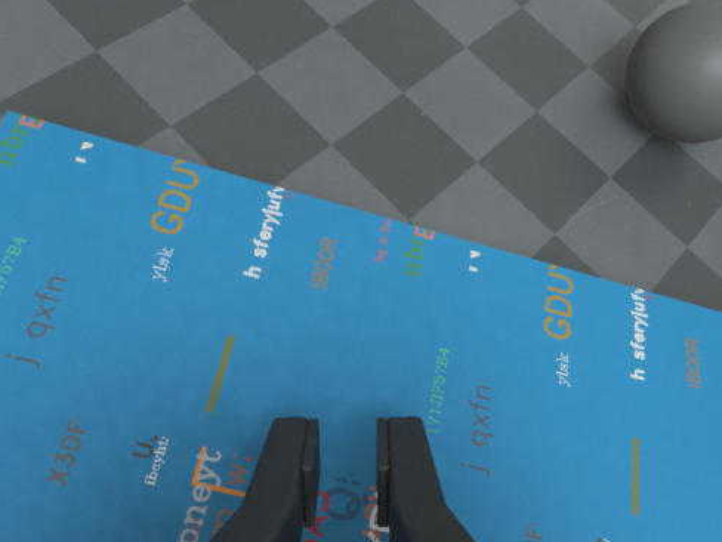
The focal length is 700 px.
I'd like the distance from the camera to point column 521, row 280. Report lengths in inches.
7.1 inches
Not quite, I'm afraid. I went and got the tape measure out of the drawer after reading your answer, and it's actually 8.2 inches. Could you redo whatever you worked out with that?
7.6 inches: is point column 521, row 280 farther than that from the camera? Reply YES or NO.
YES
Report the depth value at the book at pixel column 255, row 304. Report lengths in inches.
7.4 inches
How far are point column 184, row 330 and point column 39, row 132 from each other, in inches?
2.8 inches
